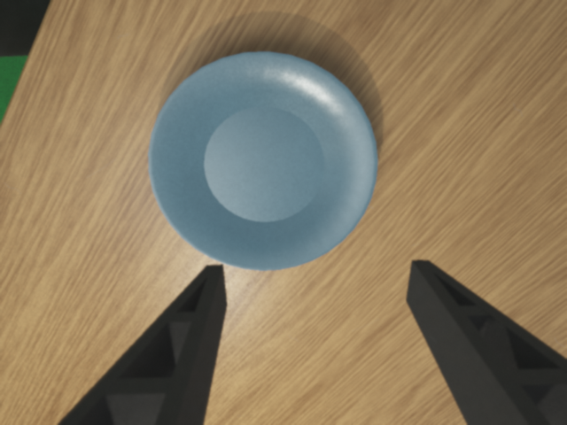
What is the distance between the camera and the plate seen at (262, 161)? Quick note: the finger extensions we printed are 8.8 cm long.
25.5 cm
